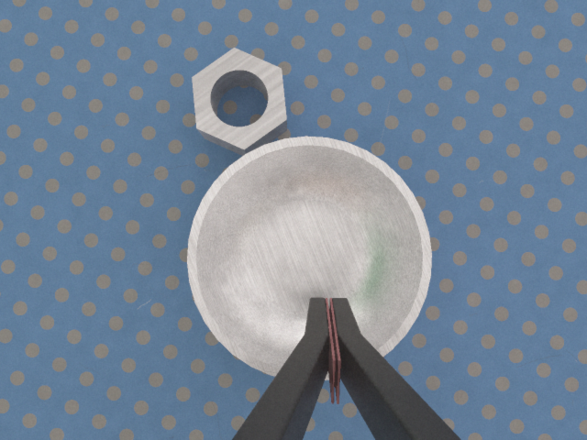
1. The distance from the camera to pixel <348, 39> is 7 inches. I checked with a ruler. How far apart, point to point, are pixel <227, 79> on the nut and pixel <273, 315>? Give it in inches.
3
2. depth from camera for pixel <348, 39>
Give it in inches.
7
